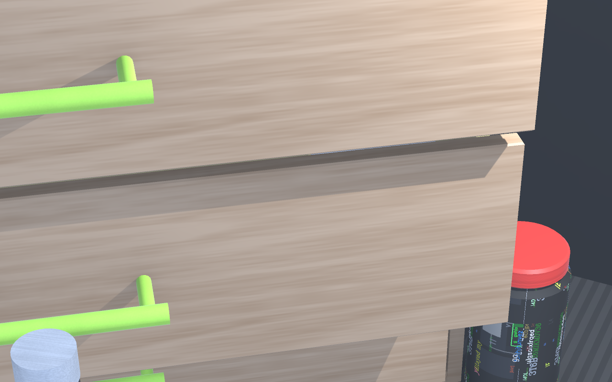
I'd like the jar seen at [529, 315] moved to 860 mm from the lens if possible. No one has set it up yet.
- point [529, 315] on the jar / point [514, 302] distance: 14 mm
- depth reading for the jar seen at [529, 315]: 846 mm
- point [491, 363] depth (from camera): 876 mm
